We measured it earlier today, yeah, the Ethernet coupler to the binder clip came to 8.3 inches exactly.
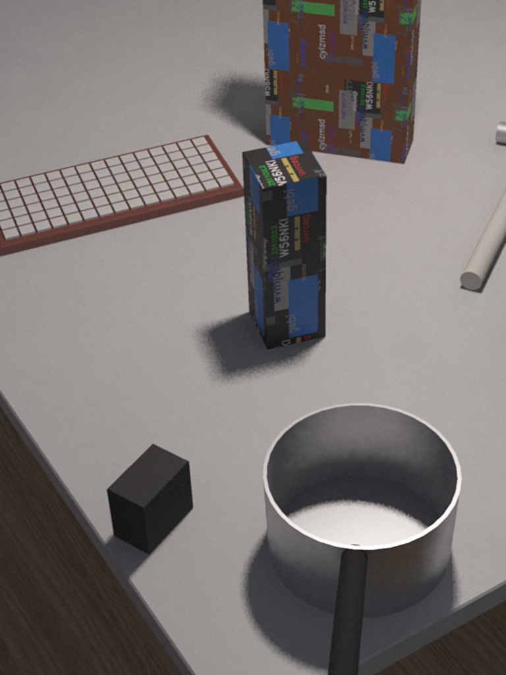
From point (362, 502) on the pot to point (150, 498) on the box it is 8 inches.
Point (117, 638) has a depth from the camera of 88.7 inches.
